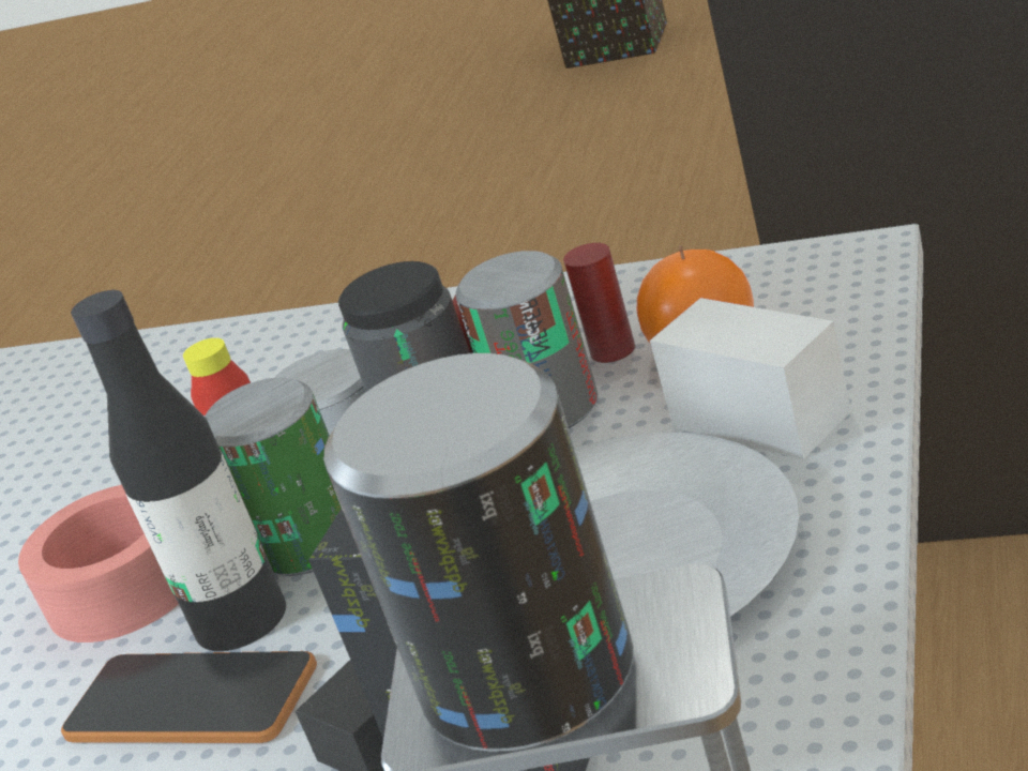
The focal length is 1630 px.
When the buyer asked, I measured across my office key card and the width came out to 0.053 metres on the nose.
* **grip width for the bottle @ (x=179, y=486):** 0.059 metres
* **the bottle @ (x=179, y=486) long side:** 0.235 metres
